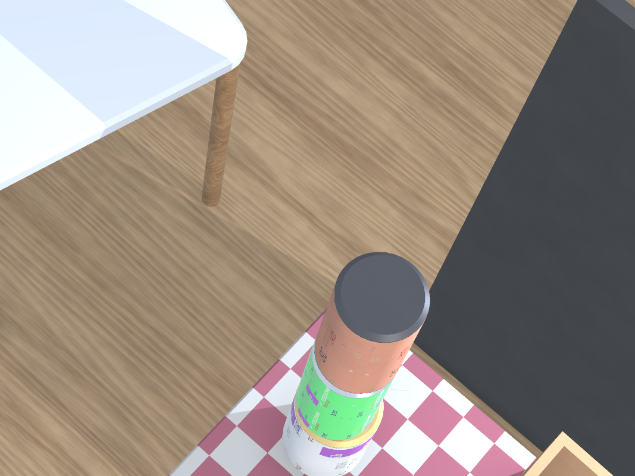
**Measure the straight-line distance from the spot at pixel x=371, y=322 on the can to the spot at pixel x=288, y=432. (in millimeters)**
305

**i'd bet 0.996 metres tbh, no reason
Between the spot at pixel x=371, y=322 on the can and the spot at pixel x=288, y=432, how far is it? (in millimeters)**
305

